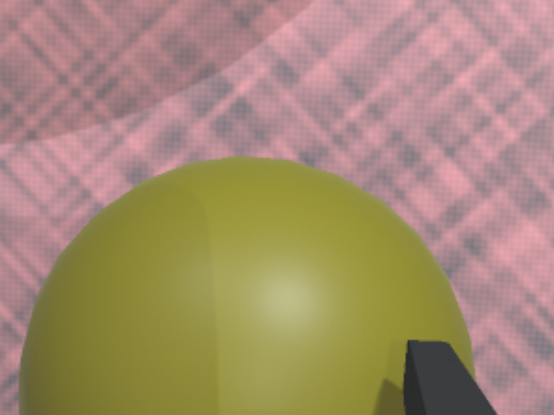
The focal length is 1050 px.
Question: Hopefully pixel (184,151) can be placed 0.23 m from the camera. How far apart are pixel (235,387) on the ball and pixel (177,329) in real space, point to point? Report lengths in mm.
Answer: 10

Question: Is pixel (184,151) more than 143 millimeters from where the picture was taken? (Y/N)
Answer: Y.

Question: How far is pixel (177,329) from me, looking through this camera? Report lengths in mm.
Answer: 126

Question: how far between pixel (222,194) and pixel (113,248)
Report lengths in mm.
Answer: 16

